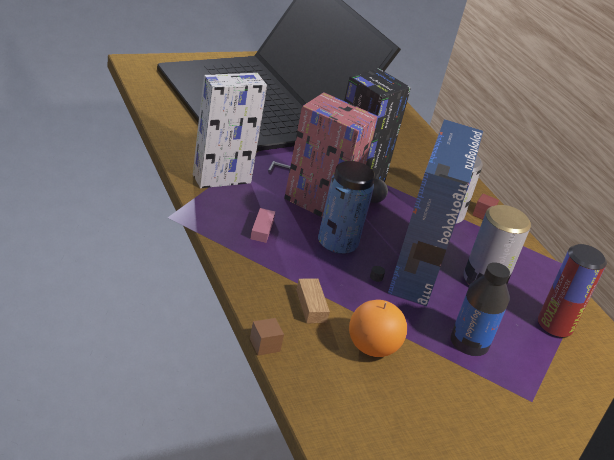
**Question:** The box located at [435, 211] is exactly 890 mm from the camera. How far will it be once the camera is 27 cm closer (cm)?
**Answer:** 62 cm.

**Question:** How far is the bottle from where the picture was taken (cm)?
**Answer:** 87.2 cm.

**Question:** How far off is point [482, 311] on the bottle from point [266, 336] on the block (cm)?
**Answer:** 22.1 cm.

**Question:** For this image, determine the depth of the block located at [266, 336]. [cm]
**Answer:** 84.2 cm.

